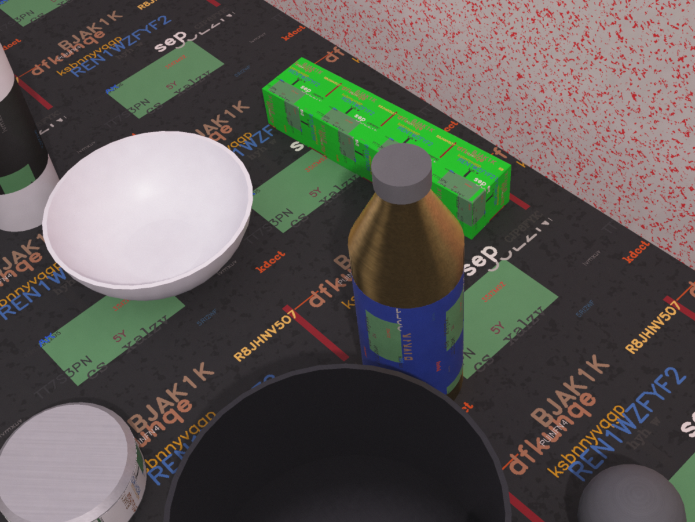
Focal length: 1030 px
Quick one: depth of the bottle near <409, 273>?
532 mm
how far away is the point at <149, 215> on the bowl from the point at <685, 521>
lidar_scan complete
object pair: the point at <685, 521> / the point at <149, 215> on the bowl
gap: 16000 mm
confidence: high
16000 mm can't be right. It looks like about 425 mm.
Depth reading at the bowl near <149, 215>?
759 mm
